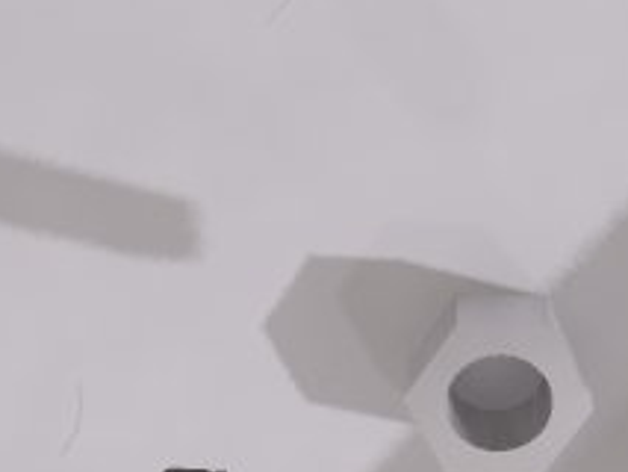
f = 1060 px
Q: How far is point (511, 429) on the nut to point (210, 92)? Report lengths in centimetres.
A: Roughly 8.9 centimetres
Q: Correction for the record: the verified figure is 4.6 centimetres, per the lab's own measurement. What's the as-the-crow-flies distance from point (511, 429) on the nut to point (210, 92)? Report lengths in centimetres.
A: 4.6 centimetres
